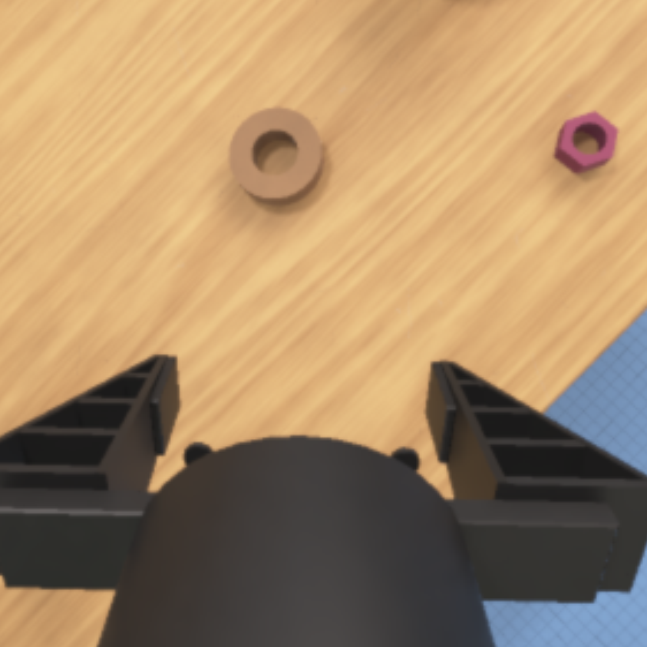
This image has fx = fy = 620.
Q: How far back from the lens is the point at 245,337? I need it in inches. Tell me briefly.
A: The camera sees the point at 245,337 at a depth of 16.7 inches.
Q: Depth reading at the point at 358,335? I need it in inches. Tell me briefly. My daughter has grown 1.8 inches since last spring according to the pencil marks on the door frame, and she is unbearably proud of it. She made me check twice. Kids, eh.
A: The range from the camera to the point at 358,335 is 16.4 inches.
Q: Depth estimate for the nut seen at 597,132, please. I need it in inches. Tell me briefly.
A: The range from the camera to the nut seen at 597,132 is 15.9 inches.
